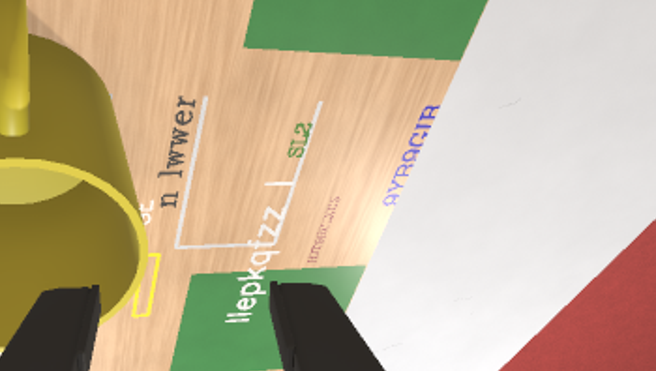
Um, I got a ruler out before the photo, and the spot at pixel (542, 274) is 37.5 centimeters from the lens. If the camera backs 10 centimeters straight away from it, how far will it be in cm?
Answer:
That comes to 47.5 centimeters.
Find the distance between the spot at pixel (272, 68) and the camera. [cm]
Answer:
Depth: 21.8 centimeters.
